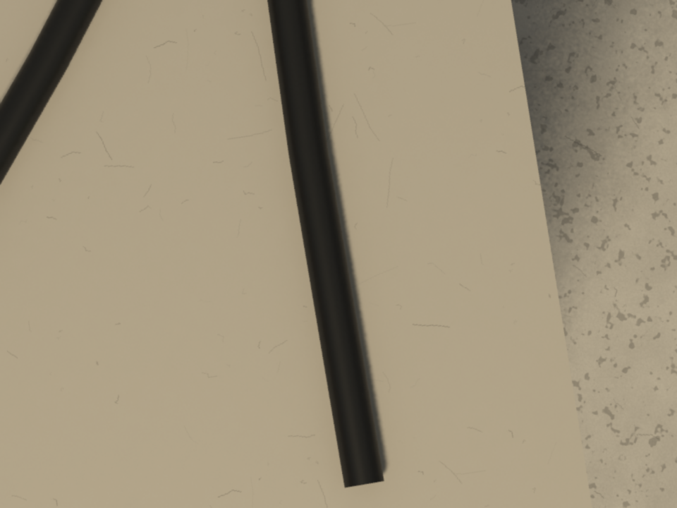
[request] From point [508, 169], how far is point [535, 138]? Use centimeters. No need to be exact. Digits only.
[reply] 57
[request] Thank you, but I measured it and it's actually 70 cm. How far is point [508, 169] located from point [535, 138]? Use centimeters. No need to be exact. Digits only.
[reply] 70
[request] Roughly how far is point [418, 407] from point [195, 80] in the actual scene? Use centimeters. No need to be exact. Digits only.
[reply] 8
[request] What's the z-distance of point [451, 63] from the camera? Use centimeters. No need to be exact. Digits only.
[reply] 45
